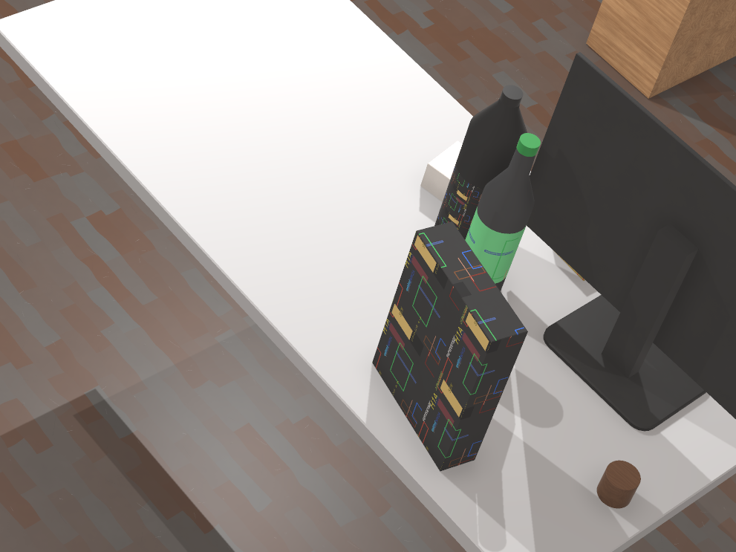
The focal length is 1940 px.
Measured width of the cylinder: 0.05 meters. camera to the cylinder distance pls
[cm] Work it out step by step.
Actual size ≈ 5.0 cm (from the question)
Endpoints: (602, 476), (634, 492)
Apparent size = √((634 − 602)² + (492 − 476)²) = 36 px
Distance from the camera = focal length × actual size / apparent size = 1940 × 5.0 / 36 = 269.4 cm
